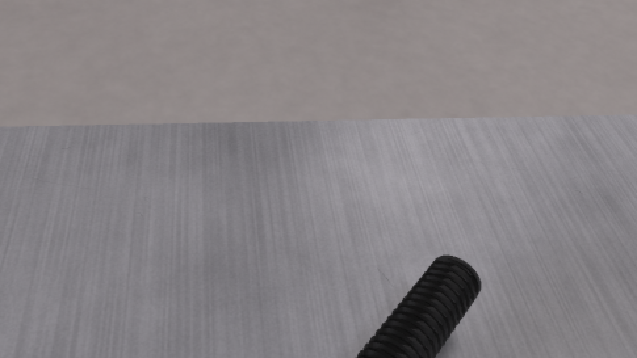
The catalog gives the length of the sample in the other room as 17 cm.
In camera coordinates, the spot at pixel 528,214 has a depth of 20.1 cm.
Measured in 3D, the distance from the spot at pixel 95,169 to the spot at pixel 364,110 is 159 cm.
